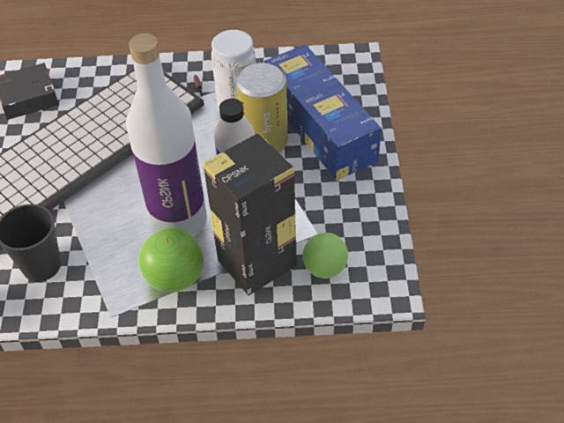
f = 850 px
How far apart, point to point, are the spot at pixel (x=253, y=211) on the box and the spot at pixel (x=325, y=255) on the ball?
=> It comes to 13.3 centimeters.
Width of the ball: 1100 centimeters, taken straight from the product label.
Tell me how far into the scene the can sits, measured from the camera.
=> The camera is 111.4 centimeters from the can.
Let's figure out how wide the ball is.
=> I think there's been a mix-up: it looks like 5.4 centimeters, not 1100 centimeters.
